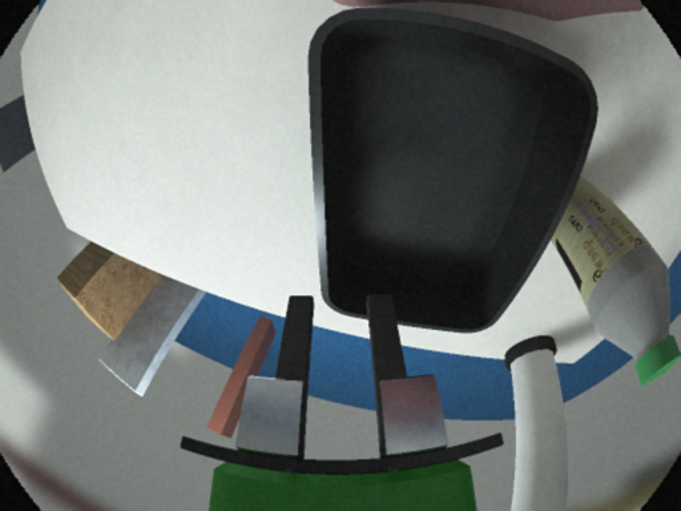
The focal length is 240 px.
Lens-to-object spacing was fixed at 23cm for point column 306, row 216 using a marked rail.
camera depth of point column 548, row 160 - 11.2cm.
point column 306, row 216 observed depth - 23cm.
